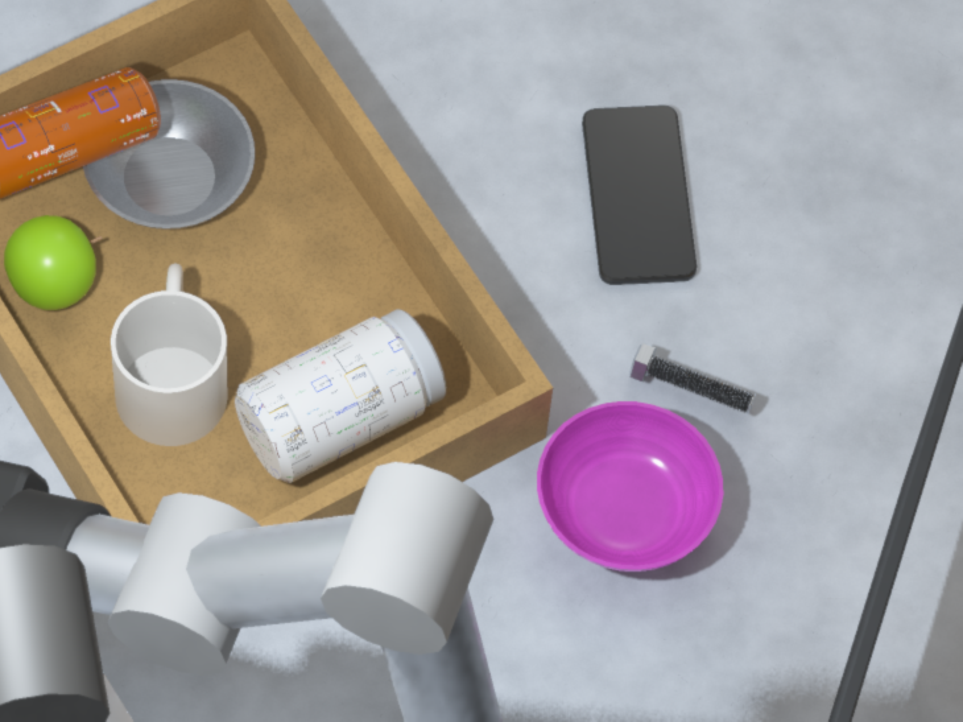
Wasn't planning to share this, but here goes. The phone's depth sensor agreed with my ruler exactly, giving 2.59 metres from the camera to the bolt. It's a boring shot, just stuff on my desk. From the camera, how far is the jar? 2.52 metres.
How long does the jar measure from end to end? 0.14 metres.
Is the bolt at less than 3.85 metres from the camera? Yes.
